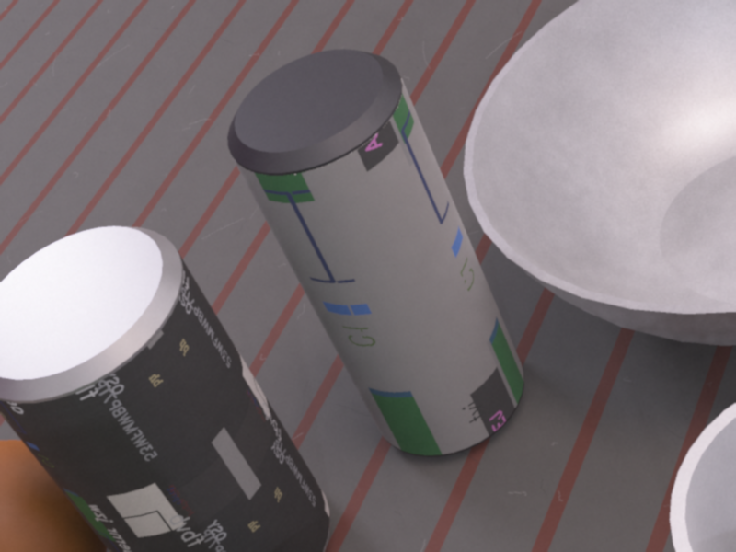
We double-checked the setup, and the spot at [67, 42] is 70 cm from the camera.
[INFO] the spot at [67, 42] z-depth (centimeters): 70
